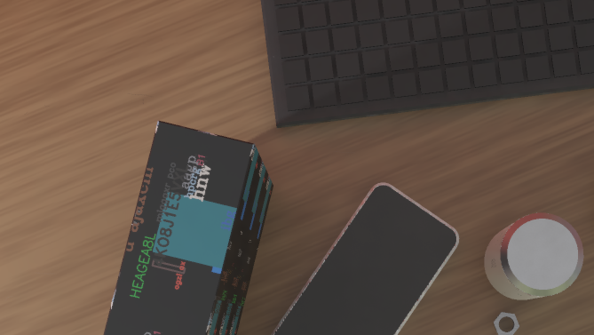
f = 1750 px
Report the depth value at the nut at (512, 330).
~1.225 metres
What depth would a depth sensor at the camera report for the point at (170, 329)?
~0.962 metres
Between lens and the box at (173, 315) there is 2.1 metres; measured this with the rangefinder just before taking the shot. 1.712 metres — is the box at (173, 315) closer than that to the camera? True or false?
False
